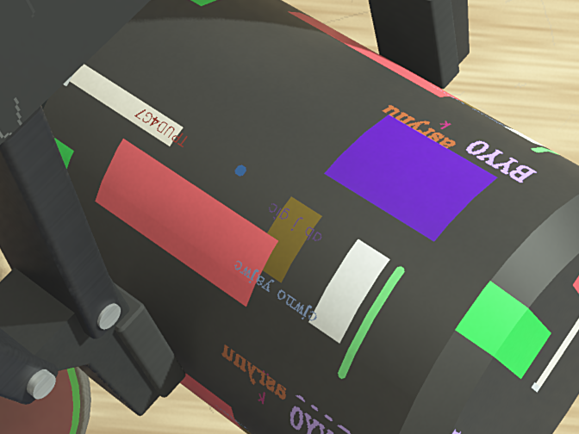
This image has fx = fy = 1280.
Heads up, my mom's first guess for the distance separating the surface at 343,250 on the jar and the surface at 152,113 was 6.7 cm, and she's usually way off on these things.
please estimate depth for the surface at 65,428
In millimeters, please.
345 millimeters.

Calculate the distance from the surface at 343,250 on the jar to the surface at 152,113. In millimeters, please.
48 millimeters.

